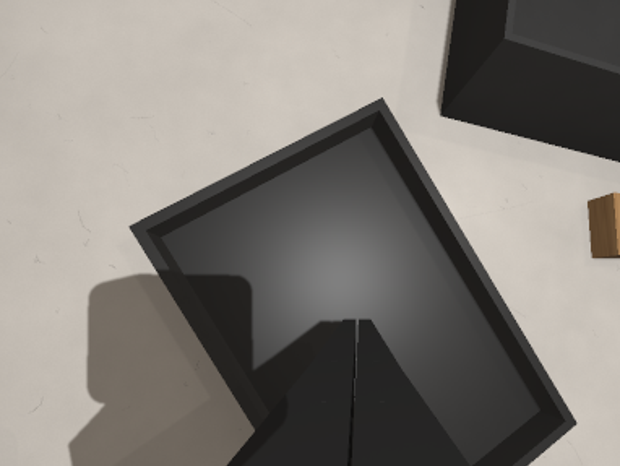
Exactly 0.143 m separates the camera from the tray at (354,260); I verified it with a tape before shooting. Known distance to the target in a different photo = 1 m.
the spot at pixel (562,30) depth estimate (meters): 0.165
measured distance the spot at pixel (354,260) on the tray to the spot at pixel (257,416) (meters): 0.064
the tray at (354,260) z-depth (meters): 0.143
